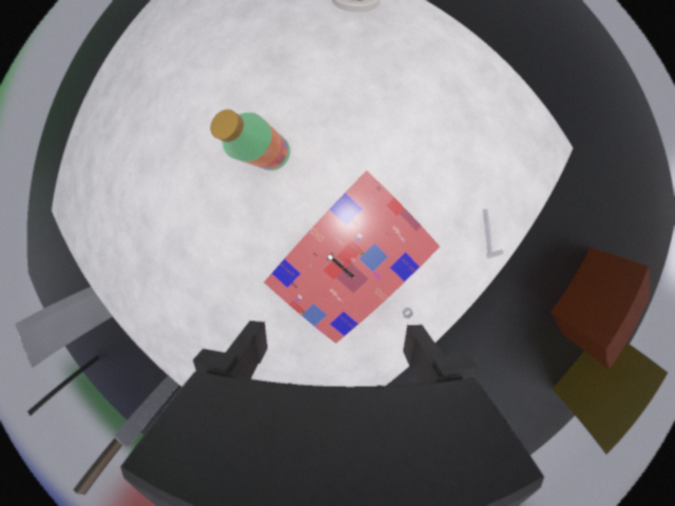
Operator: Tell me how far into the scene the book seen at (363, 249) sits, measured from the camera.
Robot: I'd estimate 306 millimetres.
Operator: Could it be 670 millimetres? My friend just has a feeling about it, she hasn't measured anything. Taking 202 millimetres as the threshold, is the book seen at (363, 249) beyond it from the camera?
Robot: yes
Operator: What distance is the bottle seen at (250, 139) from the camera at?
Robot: 200 millimetres, roughly.
